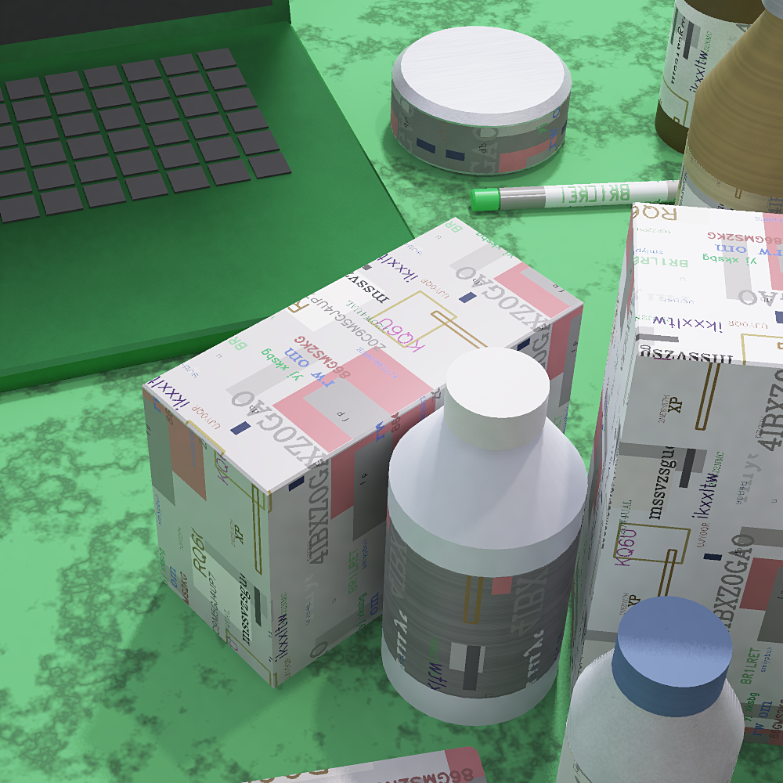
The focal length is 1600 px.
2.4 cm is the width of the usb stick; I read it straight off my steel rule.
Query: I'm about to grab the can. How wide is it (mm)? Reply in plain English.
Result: 83mm, roughly.
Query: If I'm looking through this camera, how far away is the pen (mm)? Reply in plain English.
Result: Roughly 727mm from the viewpoint.
